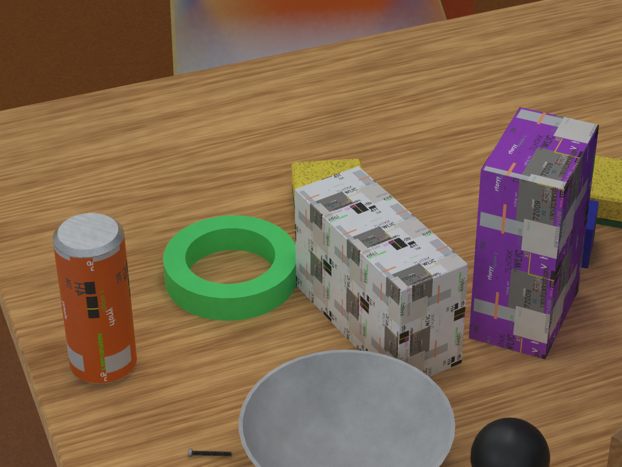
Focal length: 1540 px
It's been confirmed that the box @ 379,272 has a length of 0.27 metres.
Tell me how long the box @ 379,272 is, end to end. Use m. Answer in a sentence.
You said it's 0.27 metres.
